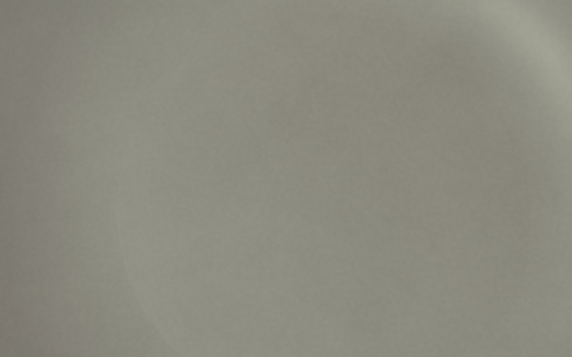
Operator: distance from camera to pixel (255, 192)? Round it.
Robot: The camera sees pixel (255, 192) at a depth of 0.22 m.
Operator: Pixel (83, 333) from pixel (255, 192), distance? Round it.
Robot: In the real scene, pixel (83, 333) and pixel (255, 192) are separated by 0.04 m, point to point.
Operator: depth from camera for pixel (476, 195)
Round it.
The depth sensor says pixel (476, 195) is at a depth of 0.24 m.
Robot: The z-distance from the camera to pixel (476, 195) is 0.24 m.
